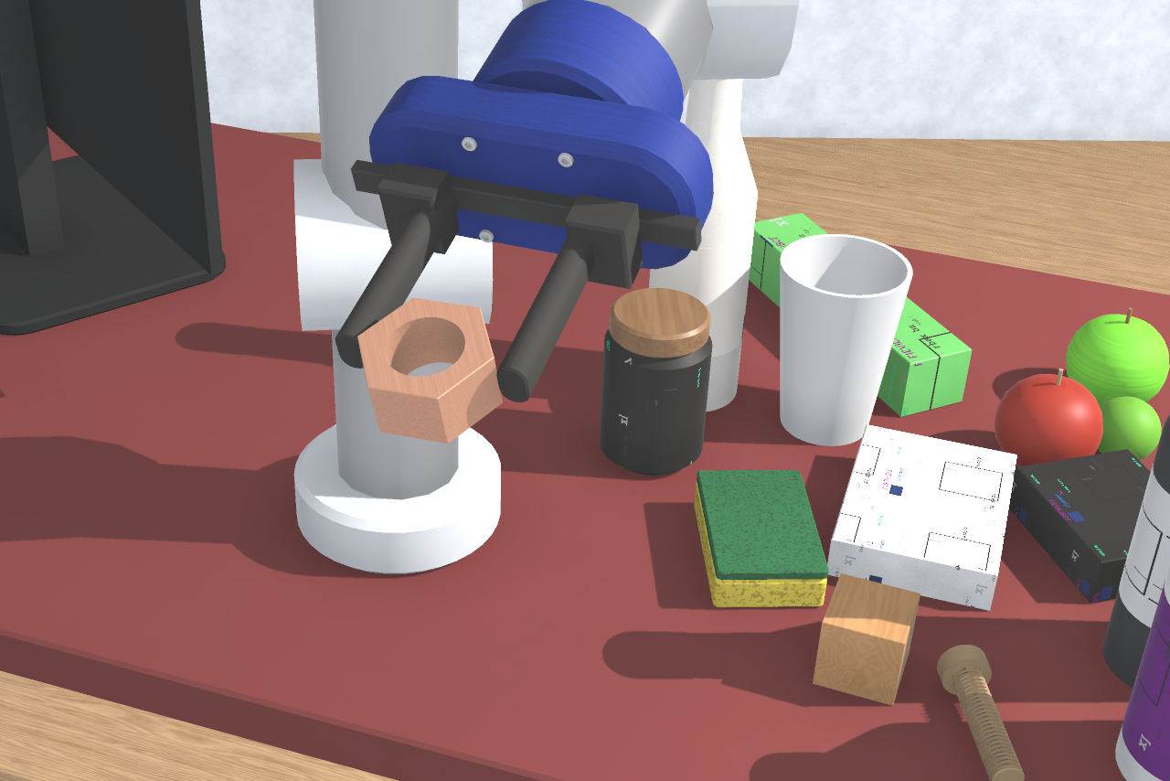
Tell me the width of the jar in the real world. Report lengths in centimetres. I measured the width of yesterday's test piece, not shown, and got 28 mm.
roughly 6 cm
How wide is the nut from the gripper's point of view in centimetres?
roughly 3.8 cm
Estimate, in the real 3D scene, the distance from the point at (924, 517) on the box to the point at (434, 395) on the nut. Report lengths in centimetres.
roughly 48.3 cm
